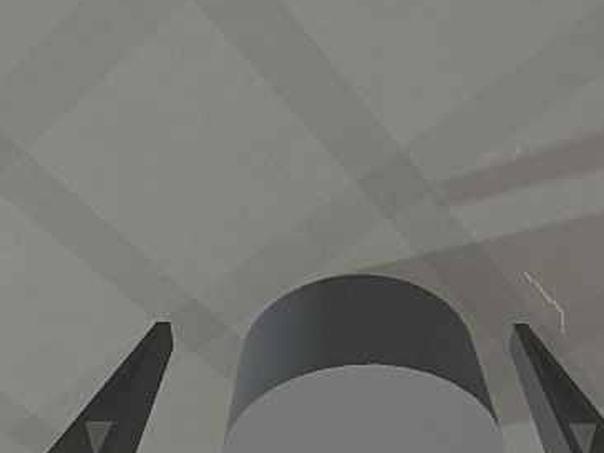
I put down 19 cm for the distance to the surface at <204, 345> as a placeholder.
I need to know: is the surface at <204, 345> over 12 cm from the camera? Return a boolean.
True
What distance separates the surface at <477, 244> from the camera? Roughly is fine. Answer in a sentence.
Measured from the camera, the surface at <477, 244> is 13 cm away.
